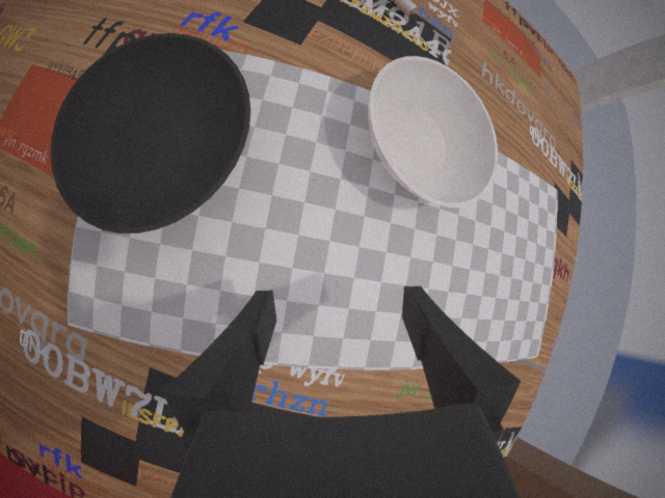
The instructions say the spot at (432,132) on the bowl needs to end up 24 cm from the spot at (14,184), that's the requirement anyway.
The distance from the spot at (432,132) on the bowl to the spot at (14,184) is 33 cm.
